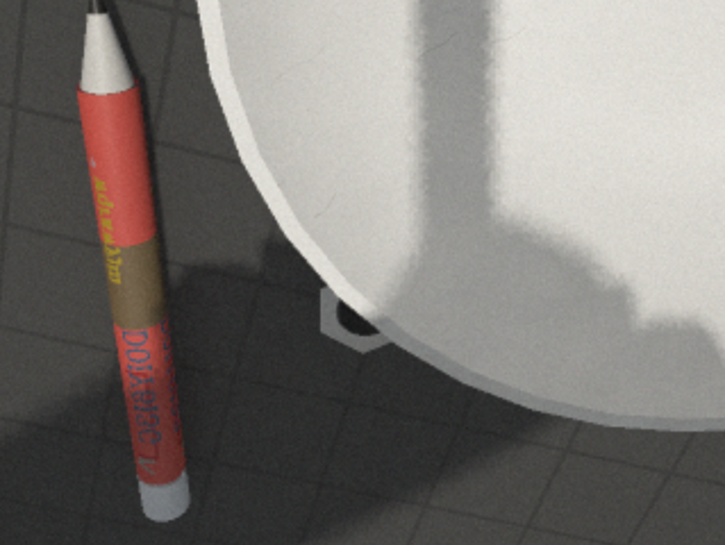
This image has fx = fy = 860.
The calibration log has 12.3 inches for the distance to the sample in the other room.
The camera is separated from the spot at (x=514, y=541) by 9.4 inches.
